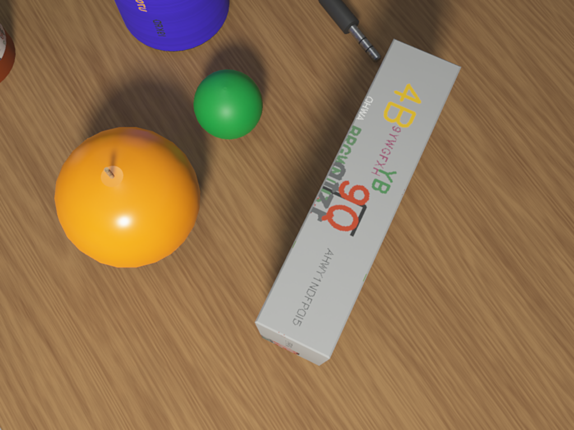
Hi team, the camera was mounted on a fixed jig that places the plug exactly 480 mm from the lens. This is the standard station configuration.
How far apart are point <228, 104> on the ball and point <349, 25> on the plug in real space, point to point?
127 mm.

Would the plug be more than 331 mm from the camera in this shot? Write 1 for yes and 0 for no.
1

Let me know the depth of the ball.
423 mm.

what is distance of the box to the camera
341 mm.

